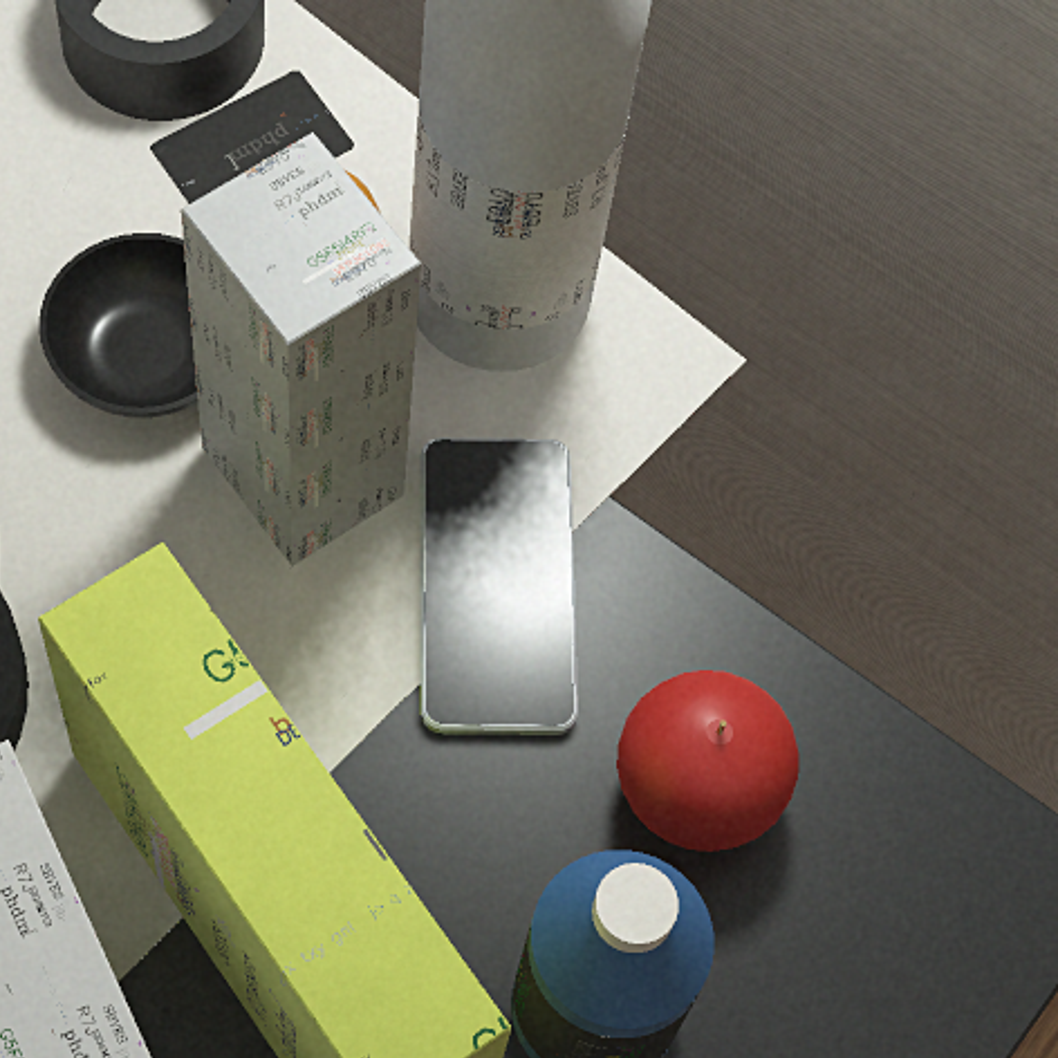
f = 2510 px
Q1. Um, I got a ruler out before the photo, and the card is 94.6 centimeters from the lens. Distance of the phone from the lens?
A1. 86.4 centimeters.

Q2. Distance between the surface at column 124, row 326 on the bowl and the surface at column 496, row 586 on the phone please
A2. 16.7 centimeters.

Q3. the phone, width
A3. 5.2 centimeters.

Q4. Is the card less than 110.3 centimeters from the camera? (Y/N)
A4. Y.

